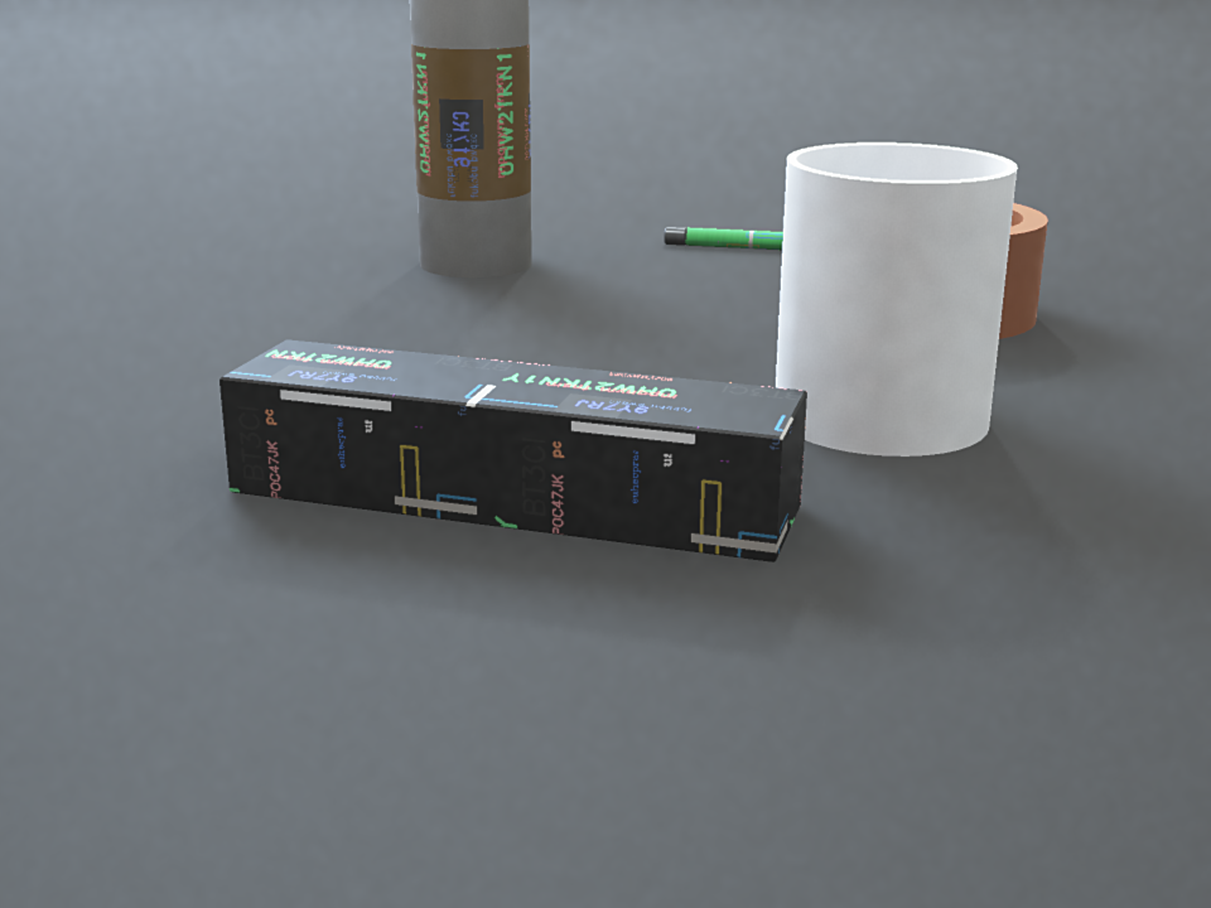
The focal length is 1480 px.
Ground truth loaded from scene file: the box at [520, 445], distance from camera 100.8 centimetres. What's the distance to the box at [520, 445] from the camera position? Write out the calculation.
Distance = 100.8 cm (as stated)
So the depth is 100.8 cm.
